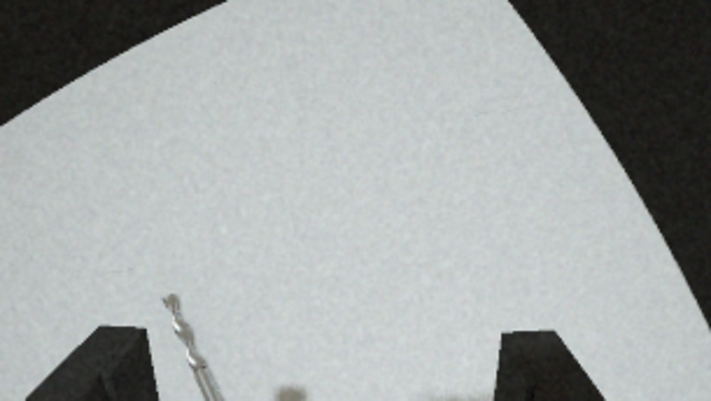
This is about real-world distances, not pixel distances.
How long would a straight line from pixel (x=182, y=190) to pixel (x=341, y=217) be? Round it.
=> 0.09 m
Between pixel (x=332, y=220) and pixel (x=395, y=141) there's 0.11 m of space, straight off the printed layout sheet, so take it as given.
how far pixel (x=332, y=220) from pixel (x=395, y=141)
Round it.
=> 0.11 m
